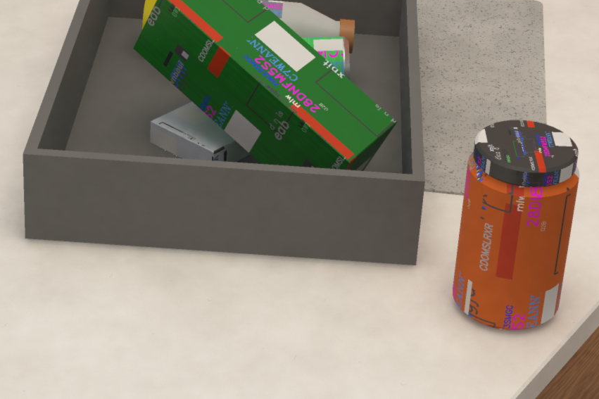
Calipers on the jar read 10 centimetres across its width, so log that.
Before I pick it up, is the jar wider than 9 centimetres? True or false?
true
